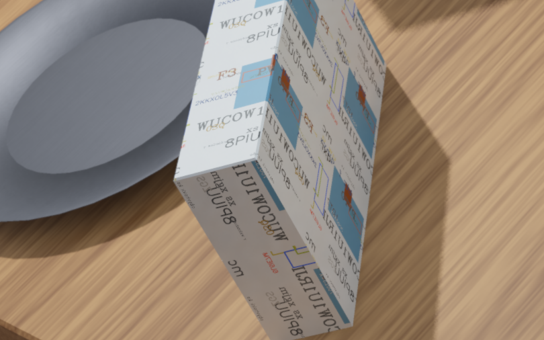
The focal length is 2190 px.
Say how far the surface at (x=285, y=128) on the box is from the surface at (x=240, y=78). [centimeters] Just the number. 2.9
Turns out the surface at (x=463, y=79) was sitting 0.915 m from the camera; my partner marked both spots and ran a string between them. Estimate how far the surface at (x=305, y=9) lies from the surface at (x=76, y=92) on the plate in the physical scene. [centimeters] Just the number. 19.7
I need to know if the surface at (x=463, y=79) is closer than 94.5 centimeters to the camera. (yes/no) Yes.
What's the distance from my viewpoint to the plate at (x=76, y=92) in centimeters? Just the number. 102.9
